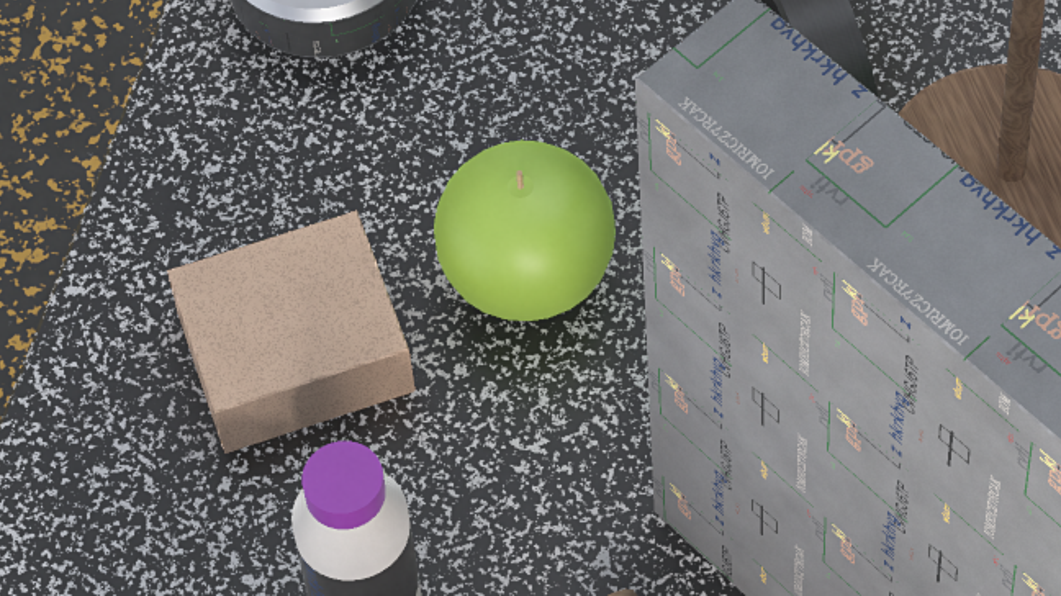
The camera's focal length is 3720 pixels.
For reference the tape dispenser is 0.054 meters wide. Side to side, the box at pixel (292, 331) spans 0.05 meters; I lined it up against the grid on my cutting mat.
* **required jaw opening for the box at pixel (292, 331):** 0.05 meters
